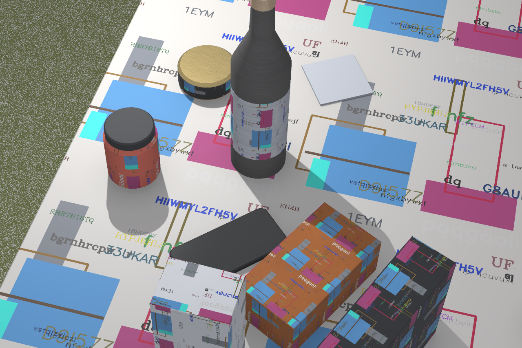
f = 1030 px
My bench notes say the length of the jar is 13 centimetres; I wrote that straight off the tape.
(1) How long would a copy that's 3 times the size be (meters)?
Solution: That comes to 0.39 metres.
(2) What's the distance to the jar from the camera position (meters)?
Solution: The depth is 1.57 metres.
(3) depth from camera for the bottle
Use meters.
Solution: 1.52 metres.
